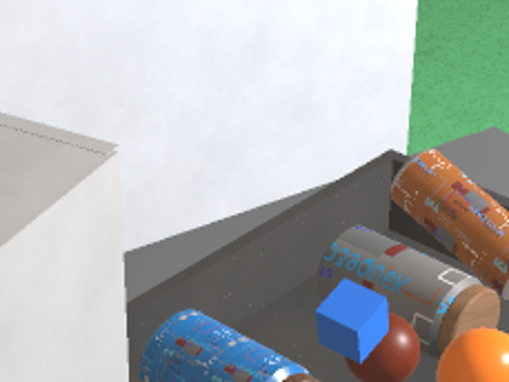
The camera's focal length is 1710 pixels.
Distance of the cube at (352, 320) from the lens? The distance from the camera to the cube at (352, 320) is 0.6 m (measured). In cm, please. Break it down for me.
Depth = 60.0 cm (from the question)
There's nothing to calculate: the depth is 60.0 cm.
